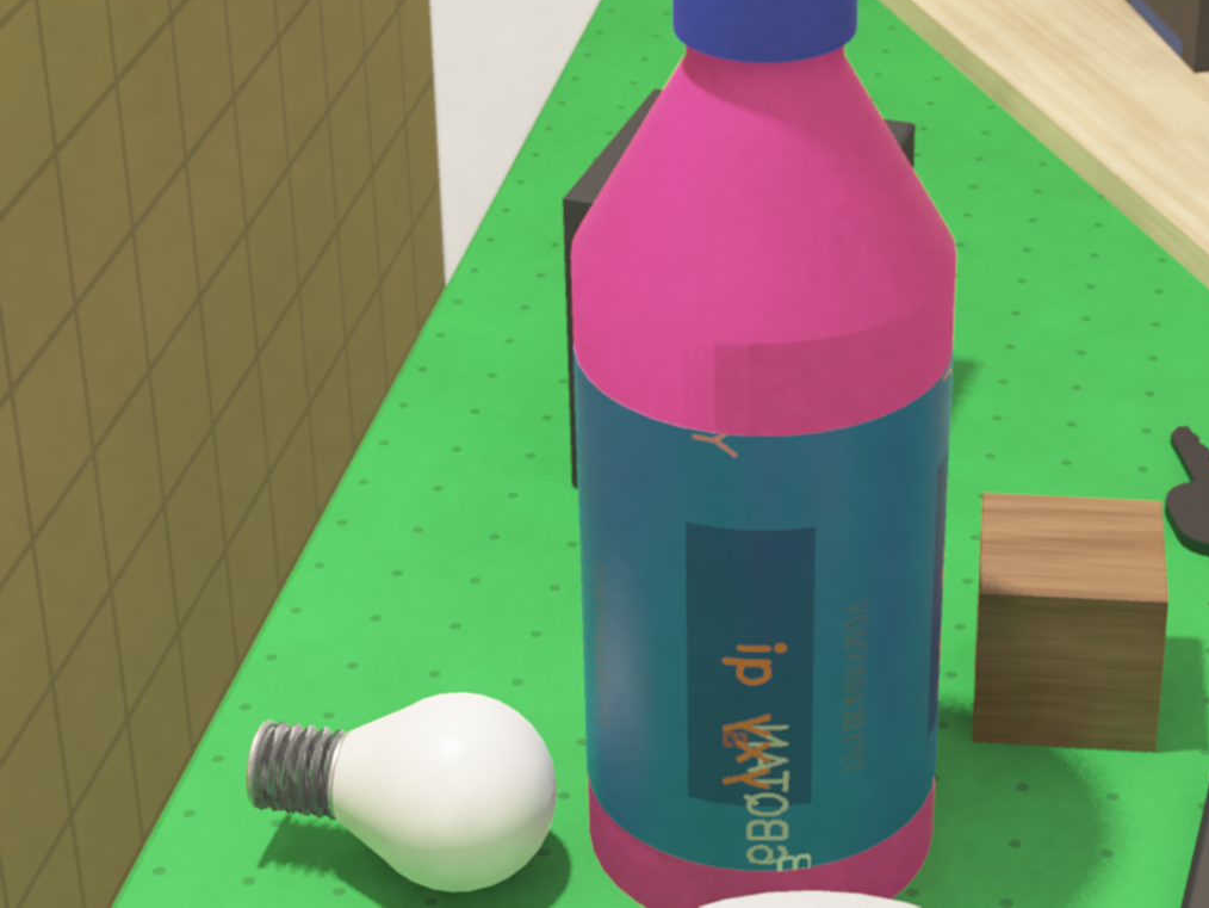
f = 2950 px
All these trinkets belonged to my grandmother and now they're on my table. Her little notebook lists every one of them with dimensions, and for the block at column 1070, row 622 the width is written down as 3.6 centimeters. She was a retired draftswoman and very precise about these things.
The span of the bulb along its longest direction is 4.8 centimeters.
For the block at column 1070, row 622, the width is 3.6 centimeters.
